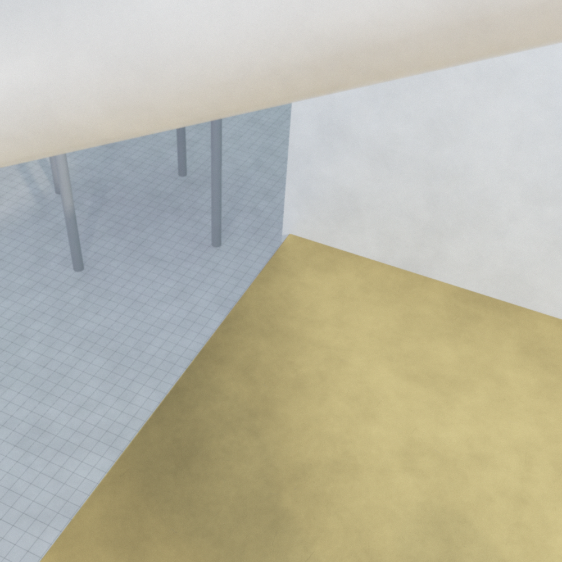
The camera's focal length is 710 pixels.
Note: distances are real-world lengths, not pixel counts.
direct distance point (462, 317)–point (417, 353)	9.1 centimetres
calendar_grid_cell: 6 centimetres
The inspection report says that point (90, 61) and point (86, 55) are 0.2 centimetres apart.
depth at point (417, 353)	80.2 centimetres
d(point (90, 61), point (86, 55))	0.2 centimetres
